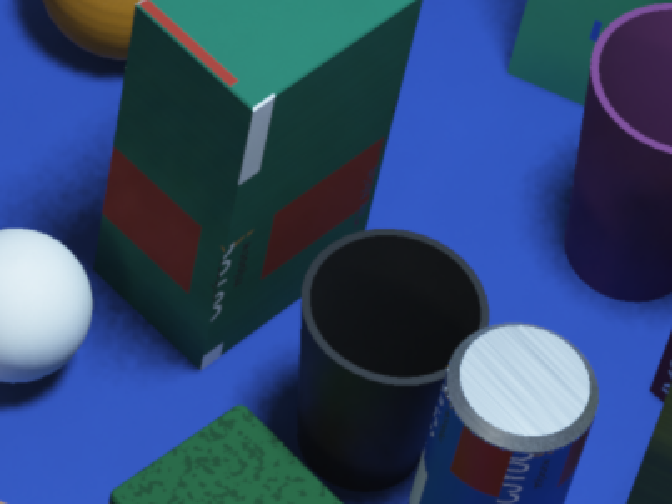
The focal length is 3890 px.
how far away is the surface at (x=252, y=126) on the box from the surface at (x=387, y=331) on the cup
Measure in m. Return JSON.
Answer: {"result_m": 0.13}
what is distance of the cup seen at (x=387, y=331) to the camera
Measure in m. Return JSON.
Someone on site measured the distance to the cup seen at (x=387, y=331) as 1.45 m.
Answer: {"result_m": 1.45}
